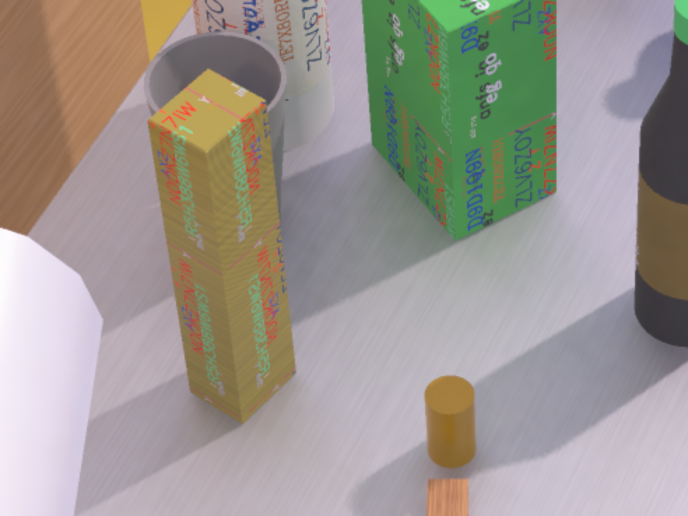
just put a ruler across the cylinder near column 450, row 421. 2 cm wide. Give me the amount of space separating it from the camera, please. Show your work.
Real span ≈ 2.0 cm (given)
Edge pixels: (426, 422), (474, 420)
Span in the image = √((474 − 426)² + (422 − 420)²) = 48 px
Focal length ≈ 2770 px
Distance = focal length × real span ÷ span in the image = 2770 × 2.0 ÷ 48 = 115.4 cm
